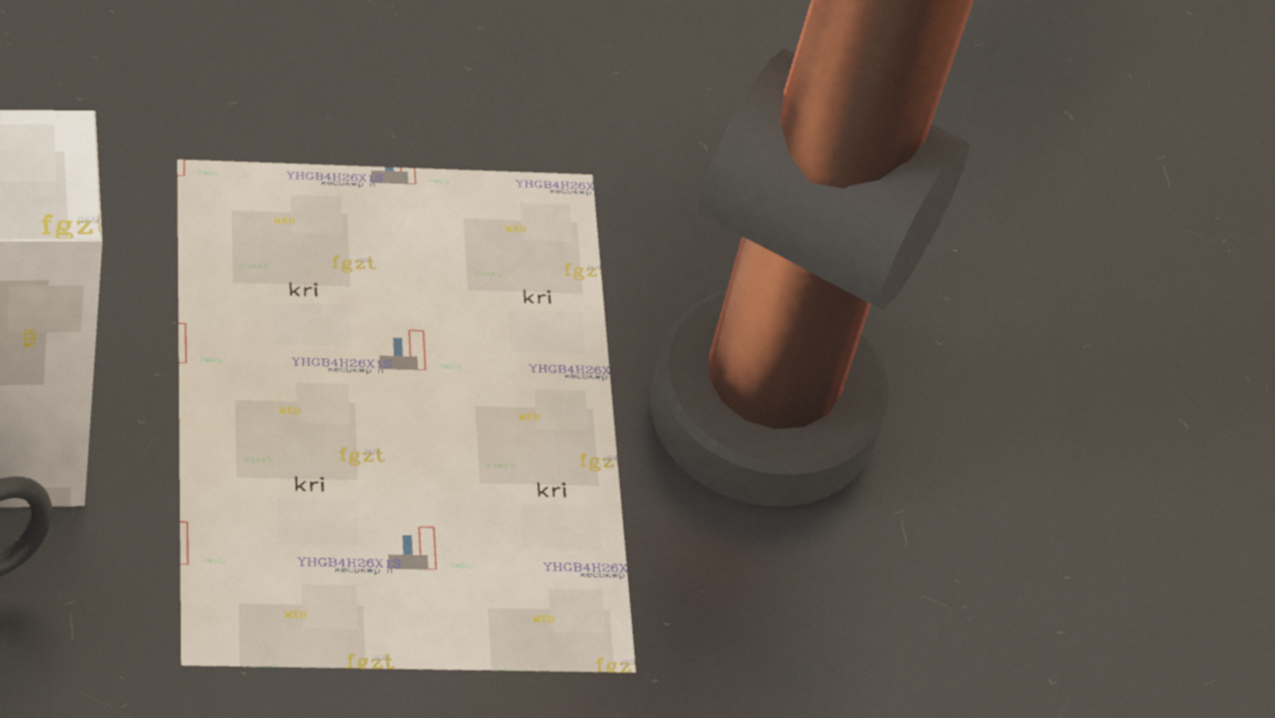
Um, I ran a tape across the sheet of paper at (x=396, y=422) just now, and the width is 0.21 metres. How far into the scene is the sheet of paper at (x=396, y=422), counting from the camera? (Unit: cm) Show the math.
Physical size = 21.0 cm (from the question)
Edge pixels: (179, 417), (612, 414)
Apparent size = sqrt((612 - 179)^2 + (417 - 414)^2) = 433 px
Focal length: about 3920 px
Distance from the camera = focal length * physical size / apparent size = 3920 * 21.0 / 433 = 190.1 cm
